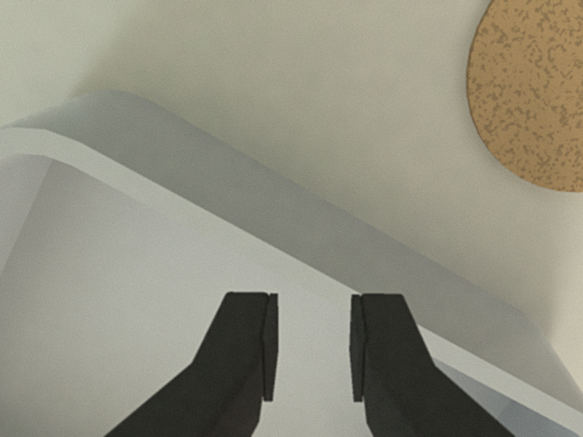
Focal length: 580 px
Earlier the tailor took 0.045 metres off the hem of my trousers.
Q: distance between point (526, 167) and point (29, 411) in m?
Approx. 0.234 metres.
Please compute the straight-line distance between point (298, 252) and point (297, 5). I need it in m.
Approx. 0.09 metres.
